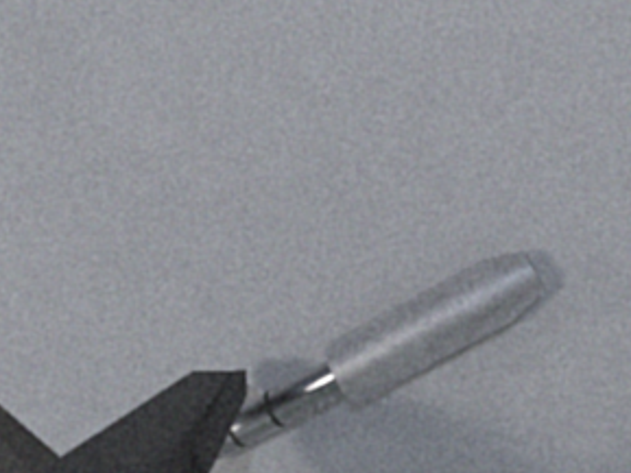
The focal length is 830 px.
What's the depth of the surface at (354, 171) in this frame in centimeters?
14.3 cm
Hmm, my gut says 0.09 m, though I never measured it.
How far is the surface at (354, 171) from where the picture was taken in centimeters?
14.3 cm
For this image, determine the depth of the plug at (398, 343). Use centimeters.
13.3 cm
